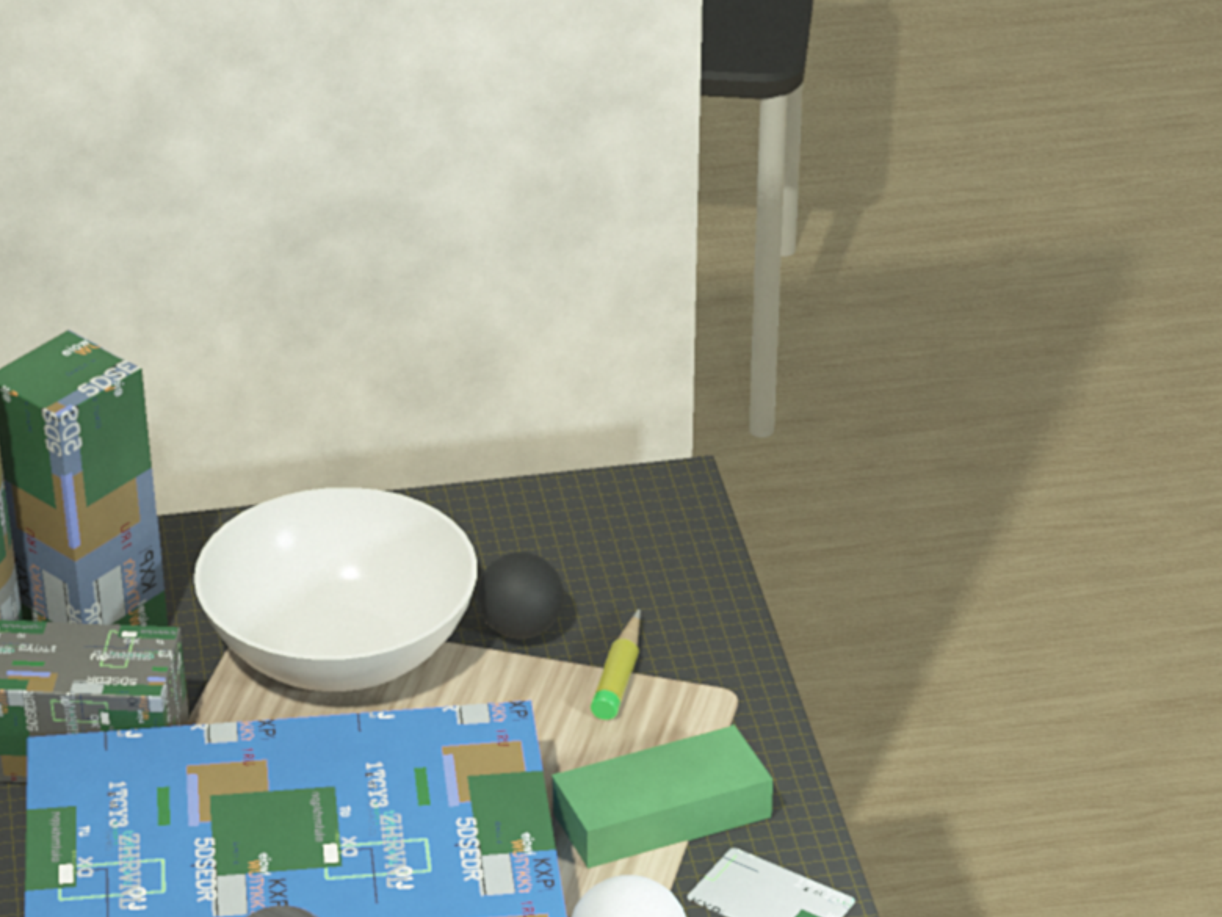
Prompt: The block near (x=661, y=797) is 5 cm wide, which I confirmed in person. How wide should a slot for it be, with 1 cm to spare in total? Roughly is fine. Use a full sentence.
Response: It works out to 6 cm.

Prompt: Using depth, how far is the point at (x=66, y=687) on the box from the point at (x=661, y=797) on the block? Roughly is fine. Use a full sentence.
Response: Between the point at (x=66, y=687) on the box and the point at (x=661, y=797) on the block, the distance is 29 cm.

